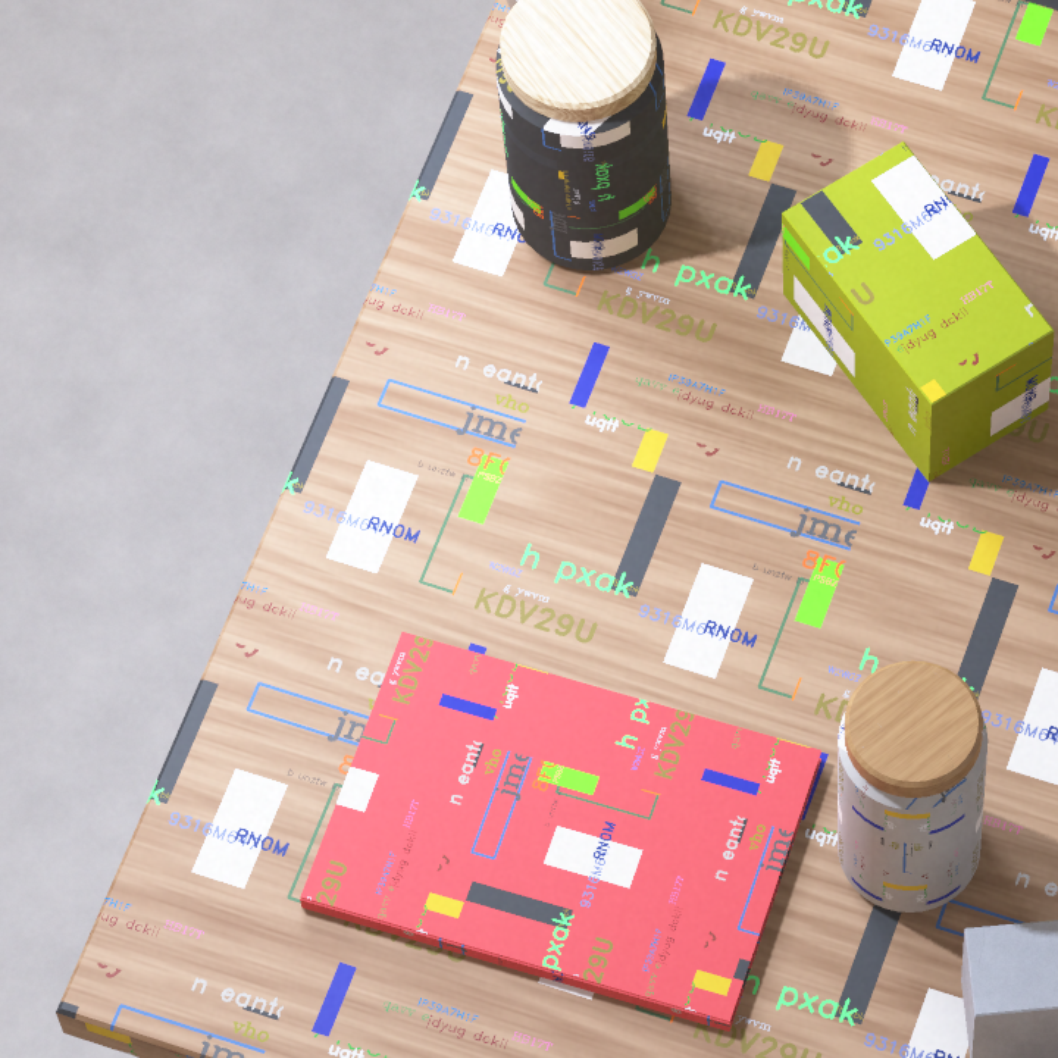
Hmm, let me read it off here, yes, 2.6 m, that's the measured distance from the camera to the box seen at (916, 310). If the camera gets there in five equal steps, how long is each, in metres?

0.52 m

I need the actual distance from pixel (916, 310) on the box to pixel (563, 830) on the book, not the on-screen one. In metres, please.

0.32 m

